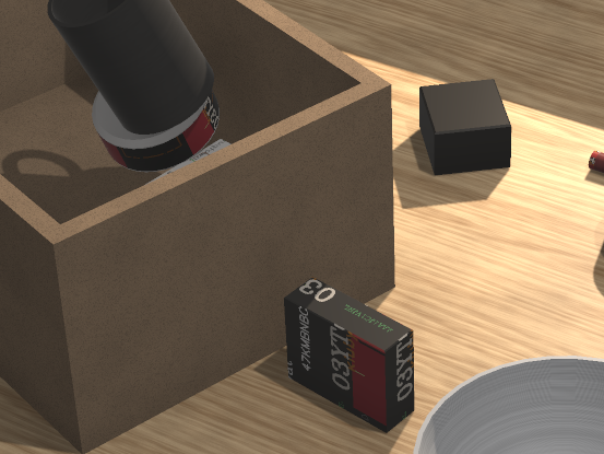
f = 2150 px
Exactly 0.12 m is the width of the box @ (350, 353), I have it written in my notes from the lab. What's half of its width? That would be 0.06 m.
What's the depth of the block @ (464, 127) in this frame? Depth: 2.01 m.
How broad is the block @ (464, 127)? 0.08 m wide.
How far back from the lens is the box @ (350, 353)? That's 1.73 m.
